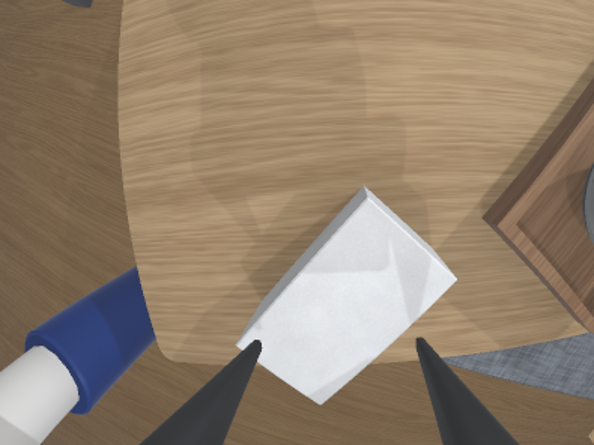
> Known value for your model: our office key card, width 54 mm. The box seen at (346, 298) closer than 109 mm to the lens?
no
